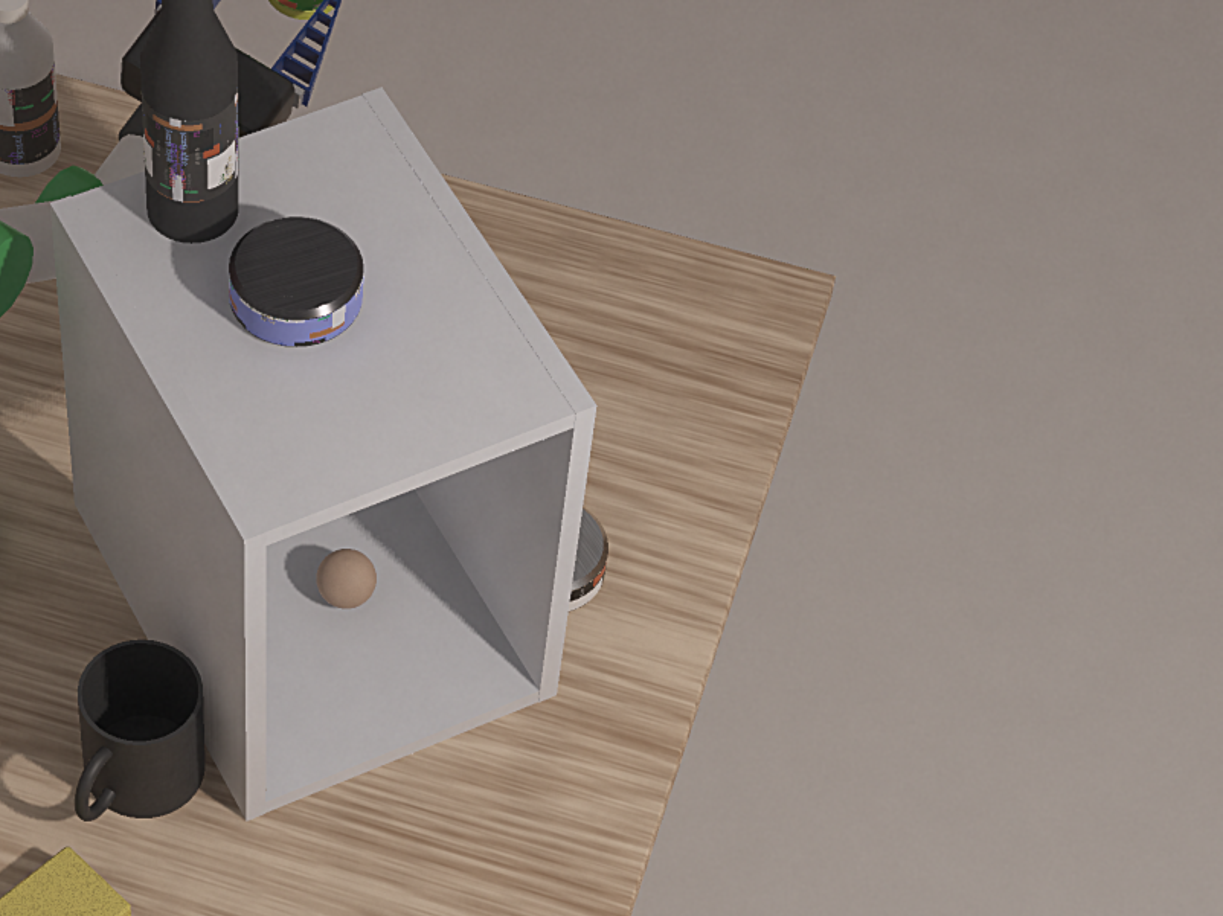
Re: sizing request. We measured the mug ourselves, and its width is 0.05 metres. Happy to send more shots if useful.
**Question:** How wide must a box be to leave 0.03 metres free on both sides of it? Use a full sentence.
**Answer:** It works out to 0.11 metres.

